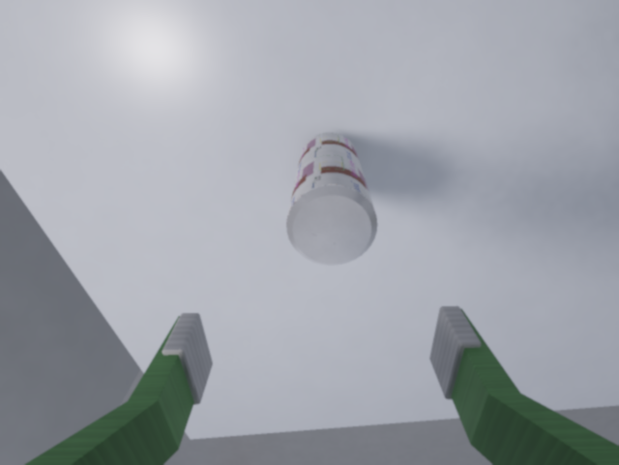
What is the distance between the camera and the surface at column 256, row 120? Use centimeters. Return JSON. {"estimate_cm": 28.5}
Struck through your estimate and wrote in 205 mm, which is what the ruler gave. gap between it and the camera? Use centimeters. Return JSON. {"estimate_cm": 20.5}
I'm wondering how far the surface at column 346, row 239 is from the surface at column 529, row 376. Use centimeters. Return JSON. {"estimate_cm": 30.4}
